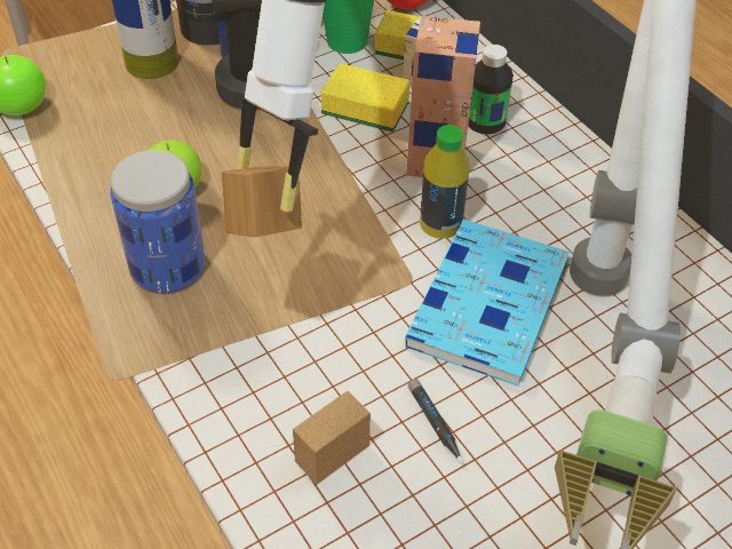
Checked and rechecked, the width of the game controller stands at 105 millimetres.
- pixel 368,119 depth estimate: 1361 millimetres
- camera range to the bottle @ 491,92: 1309 millimetres
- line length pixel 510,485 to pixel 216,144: 601 millimetres
